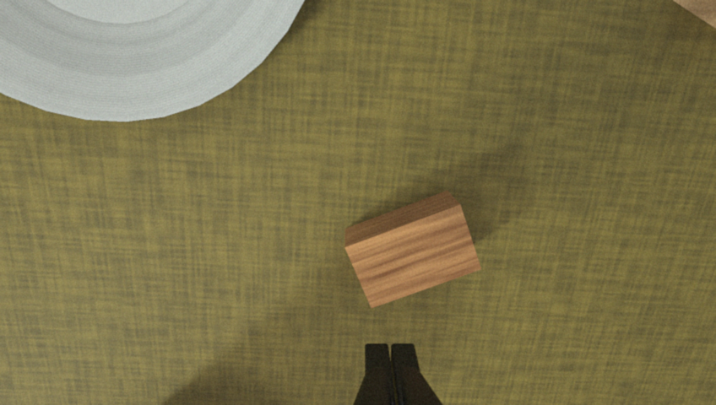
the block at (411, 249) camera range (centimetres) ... 19
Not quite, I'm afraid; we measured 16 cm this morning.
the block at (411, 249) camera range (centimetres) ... 16
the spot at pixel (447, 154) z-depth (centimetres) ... 17
